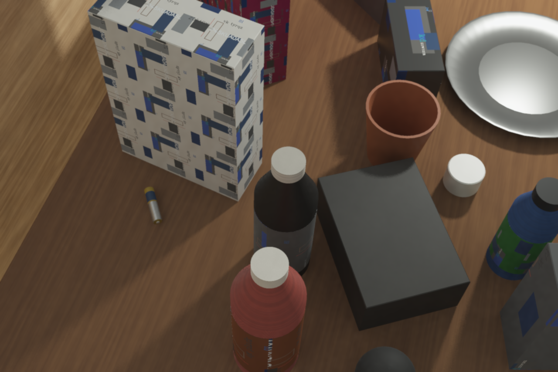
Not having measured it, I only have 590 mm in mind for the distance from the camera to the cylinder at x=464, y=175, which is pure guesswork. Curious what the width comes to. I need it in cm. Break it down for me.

Distance: about 82.1 cm
Endpoints: (446, 167), (480, 183)
Span in the image = sqrt((480 - 446)^2 + (183 - 167)^2) = 38 px
Focal length: about 740 px
Real span = distance * span in the image / focal length = 82.1 * 38 / 740 = 4.2 cm
